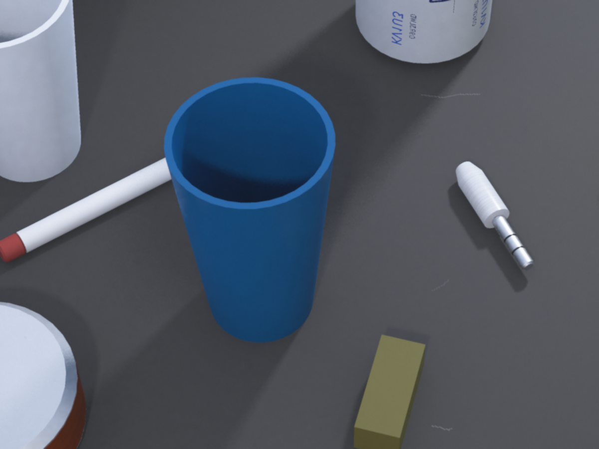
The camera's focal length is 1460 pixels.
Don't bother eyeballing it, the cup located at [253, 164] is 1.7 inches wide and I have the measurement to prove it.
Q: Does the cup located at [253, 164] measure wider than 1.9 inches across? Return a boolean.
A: false
